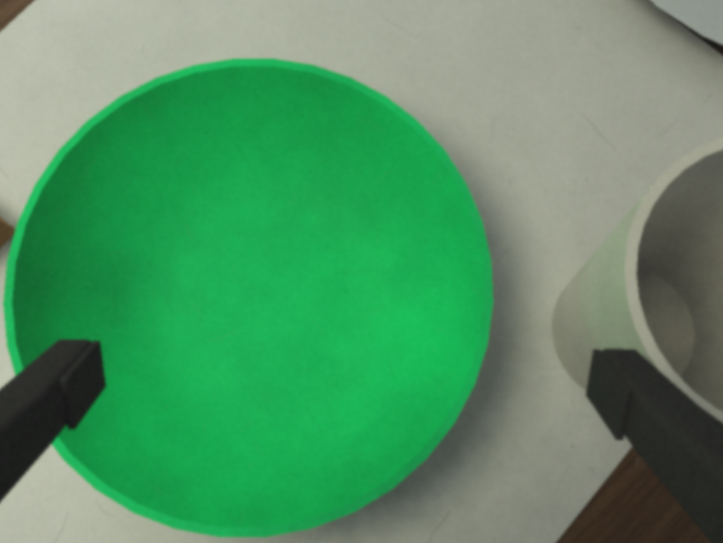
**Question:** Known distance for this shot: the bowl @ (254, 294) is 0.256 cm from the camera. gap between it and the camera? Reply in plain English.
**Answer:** About 0.256 m, going by the photo. Is 0.256 cm a typo?

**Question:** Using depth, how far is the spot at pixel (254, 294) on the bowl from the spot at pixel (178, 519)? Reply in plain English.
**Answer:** Looks like 0.089 m.

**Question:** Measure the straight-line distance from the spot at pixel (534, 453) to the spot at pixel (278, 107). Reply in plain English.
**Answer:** Straight line: 0.163 m.

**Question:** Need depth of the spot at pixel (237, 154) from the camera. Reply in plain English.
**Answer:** 0.259 m.

